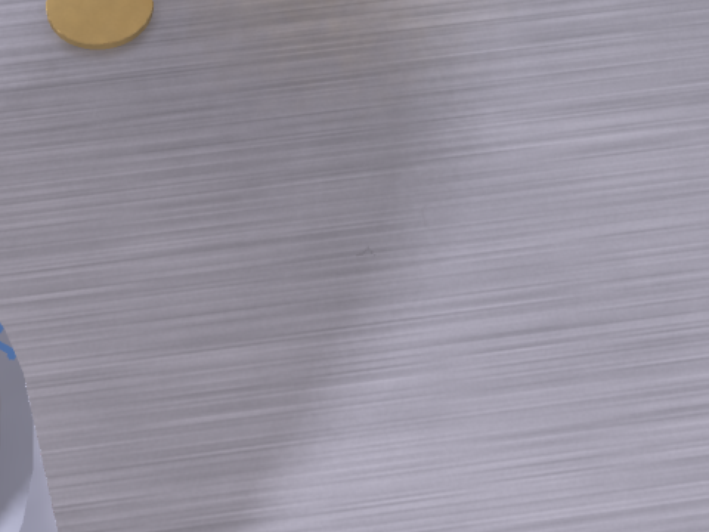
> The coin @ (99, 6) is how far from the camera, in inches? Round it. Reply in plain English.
Relative to the camera, the coin @ (99, 6) sits at a depth of 17 in.
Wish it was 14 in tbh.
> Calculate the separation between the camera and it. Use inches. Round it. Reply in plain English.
The depth of the coin @ (99, 6) is 17 in.
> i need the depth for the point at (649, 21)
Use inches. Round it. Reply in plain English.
Relative to the camera, the point at (649, 21) sits at a depth of 18 in.
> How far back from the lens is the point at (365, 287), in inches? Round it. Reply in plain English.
Seen from the camera, the point at (365, 287) lies at a depth of 16 in.
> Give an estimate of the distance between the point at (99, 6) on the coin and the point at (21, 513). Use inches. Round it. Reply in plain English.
In the real scene, the point at (99, 6) on the coin and the point at (21, 513) are separated by 8 in, point to point.
